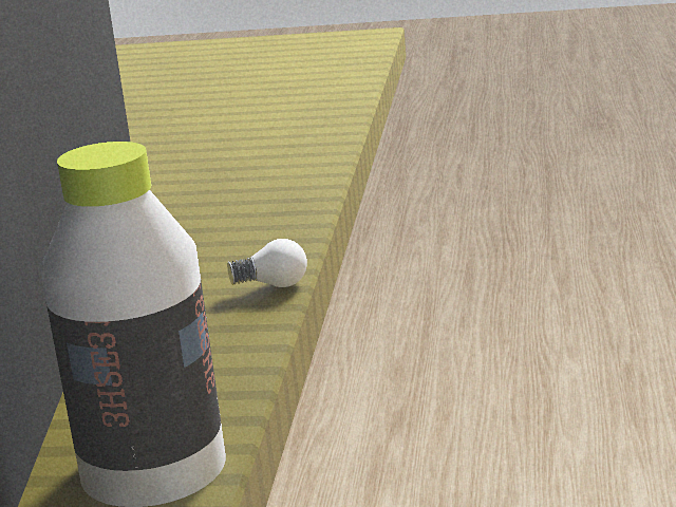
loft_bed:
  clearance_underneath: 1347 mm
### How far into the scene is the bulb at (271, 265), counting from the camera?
About 615 mm.

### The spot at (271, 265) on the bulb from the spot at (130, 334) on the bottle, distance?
About 188 mm.

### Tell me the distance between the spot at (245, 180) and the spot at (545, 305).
About 1686 mm.

